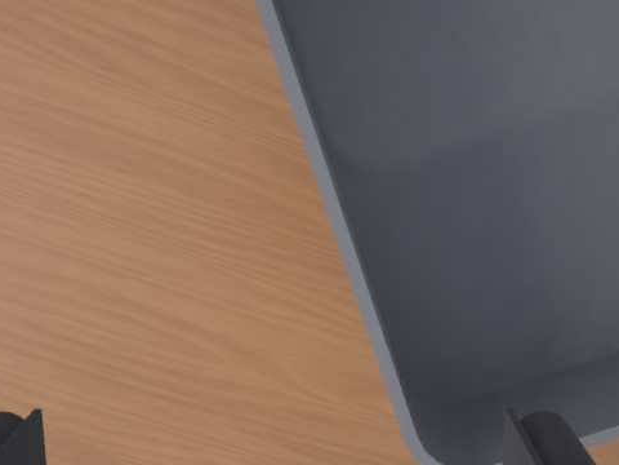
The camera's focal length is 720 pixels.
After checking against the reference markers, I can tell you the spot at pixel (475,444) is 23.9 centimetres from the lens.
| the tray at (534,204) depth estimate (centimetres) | 25.4 |
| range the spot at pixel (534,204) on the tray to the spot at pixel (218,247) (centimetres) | 11.5 |
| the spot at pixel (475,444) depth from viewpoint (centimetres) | 23.9 |
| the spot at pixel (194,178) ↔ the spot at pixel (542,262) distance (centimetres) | 12.9 |
